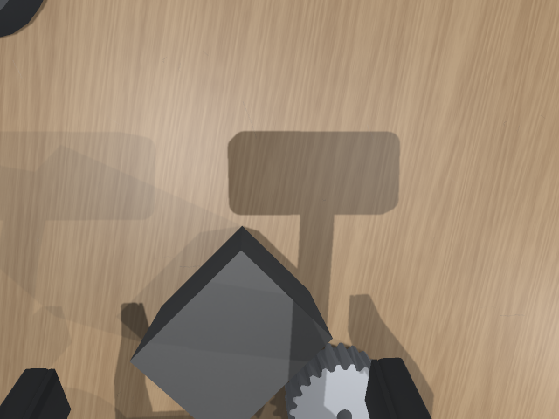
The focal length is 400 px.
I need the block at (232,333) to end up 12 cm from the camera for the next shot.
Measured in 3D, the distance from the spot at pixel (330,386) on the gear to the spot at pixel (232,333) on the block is 6.2 cm.
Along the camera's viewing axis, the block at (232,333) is 13.1 cm out.
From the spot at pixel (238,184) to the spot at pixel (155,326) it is 6.8 cm.
